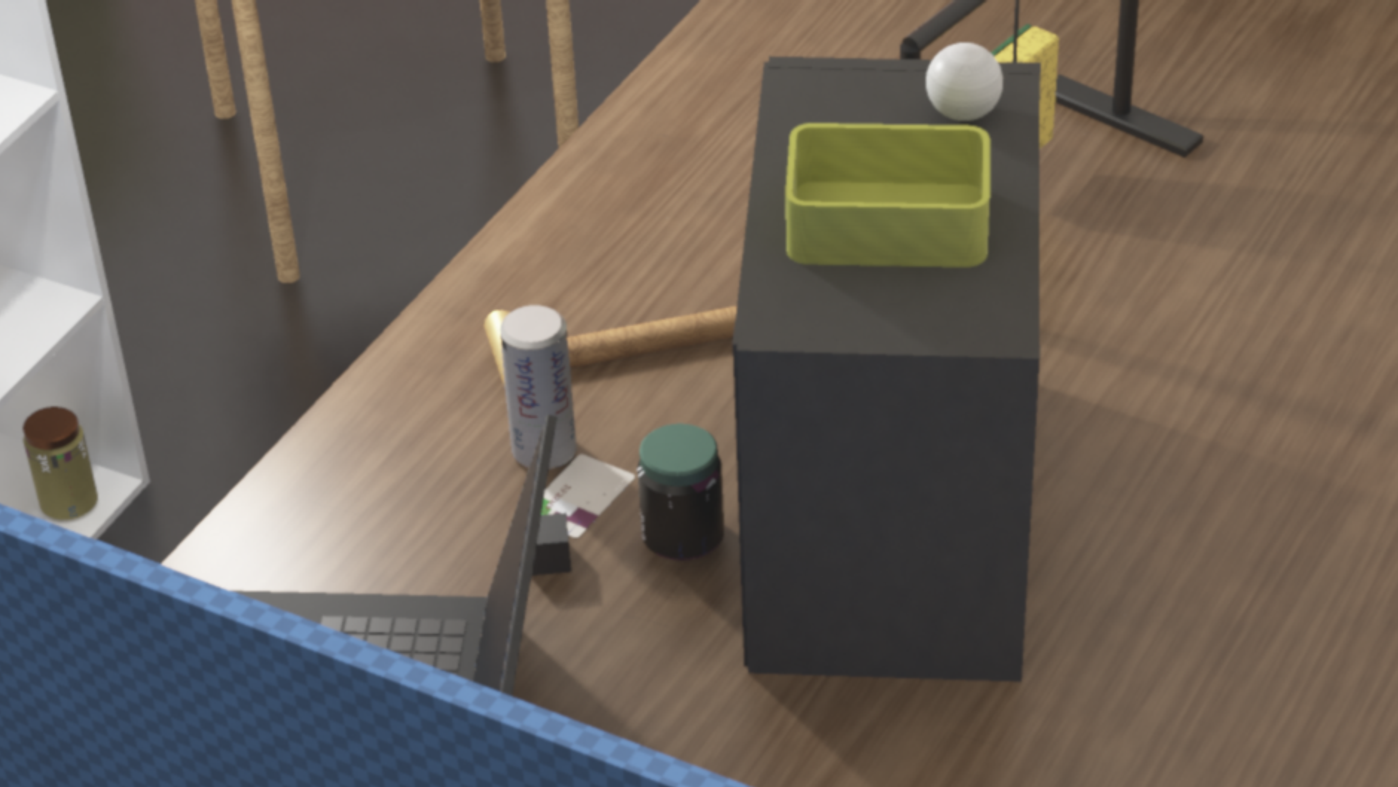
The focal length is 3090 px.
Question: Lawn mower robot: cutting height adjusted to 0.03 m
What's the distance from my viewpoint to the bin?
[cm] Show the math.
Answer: Actual size: about 14.7 cm
Opposite edges: (785, 193), (988, 196)
Size in pixels = sqrt((988 - 785)^2 + (196 - 193)^2) = 203 px
Depth = focal length * actual size / size in pixels = 3090 * 14.7 / 203 = 223.8 cm
